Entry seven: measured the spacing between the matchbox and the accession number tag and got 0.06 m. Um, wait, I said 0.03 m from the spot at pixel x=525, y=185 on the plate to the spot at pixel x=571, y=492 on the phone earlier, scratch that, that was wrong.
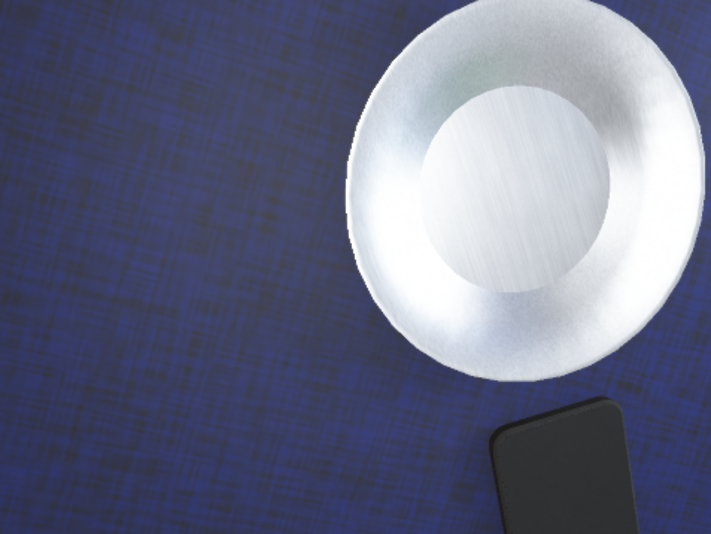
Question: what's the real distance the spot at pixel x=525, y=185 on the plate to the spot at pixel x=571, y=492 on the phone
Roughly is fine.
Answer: Around 0.15 m.

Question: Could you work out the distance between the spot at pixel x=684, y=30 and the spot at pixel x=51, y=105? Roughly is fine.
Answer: Around 0.28 m, point to point.

